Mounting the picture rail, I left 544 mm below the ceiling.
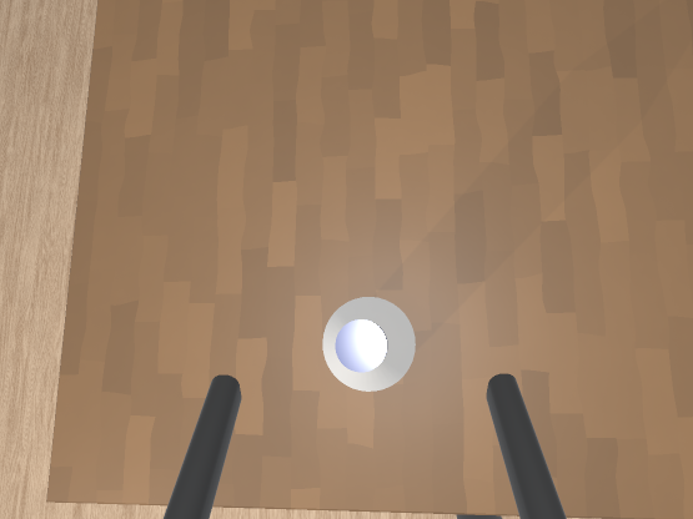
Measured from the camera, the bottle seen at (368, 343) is 286 mm away.
